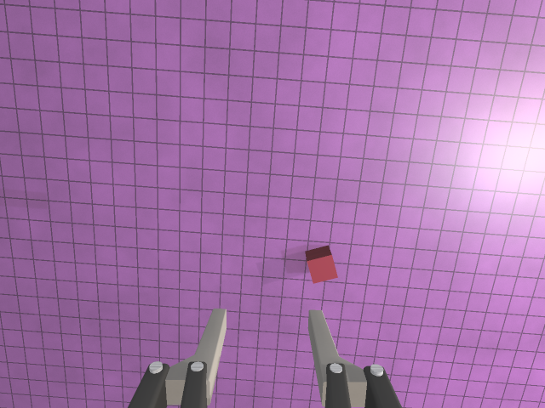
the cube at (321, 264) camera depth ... 0.323 m.
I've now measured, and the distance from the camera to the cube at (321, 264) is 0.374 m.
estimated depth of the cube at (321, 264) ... 0.374 m.
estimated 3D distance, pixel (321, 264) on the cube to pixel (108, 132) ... 0.269 m.
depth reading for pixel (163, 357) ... 0.441 m.
